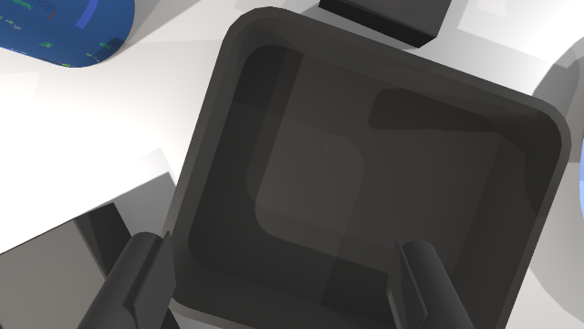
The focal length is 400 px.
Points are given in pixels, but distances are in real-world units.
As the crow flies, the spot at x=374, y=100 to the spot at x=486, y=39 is 82mm.
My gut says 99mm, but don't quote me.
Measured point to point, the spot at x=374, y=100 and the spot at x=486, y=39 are 82mm apart.
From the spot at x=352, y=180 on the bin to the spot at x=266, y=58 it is 93mm.
